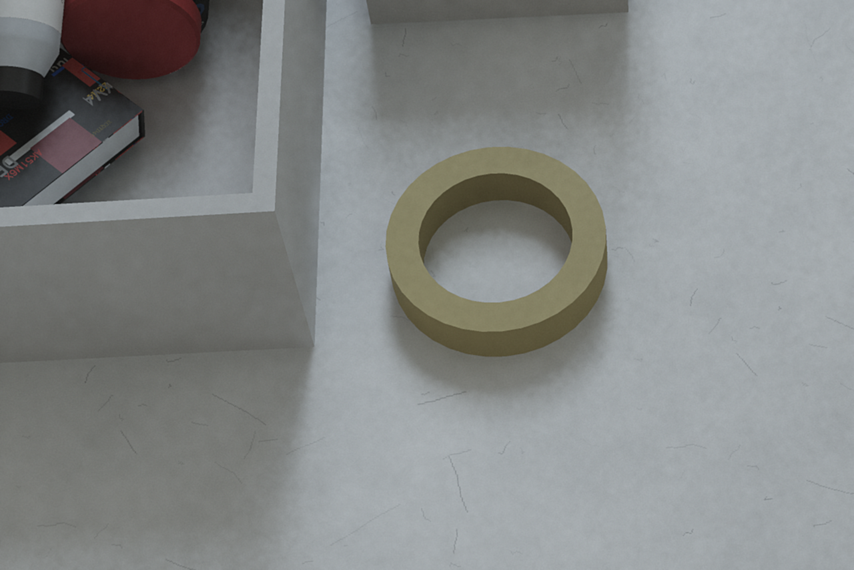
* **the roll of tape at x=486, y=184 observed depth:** 106.5 centimeters
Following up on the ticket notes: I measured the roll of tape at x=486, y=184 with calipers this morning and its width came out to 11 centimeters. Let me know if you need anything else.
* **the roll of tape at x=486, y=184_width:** 11 centimeters
